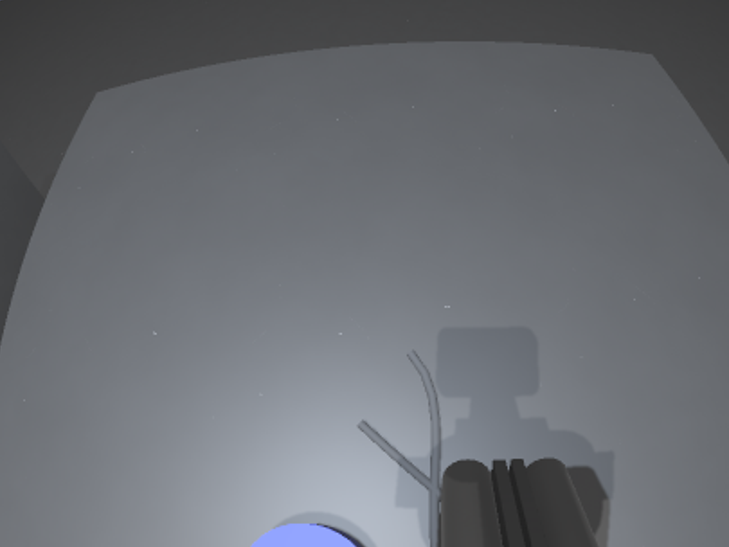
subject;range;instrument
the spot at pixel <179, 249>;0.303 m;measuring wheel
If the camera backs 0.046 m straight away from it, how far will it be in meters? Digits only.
0.349

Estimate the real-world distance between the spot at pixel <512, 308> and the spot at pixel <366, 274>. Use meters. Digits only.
0.09

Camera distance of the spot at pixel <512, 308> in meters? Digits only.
0.26

